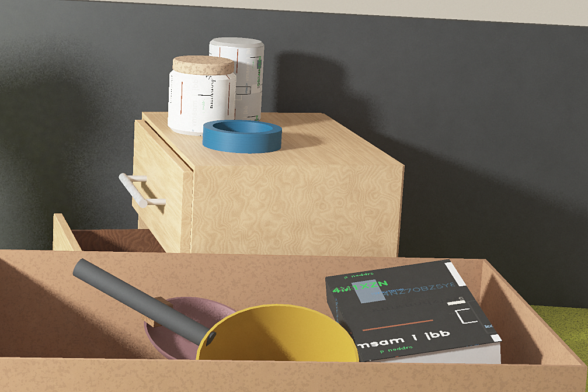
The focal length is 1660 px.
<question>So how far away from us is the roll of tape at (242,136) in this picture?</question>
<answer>204 centimetres</answer>
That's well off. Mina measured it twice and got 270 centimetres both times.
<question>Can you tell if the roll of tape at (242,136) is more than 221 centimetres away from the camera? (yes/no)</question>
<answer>yes</answer>
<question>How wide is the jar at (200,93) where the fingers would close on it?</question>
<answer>11 centimetres</answer>
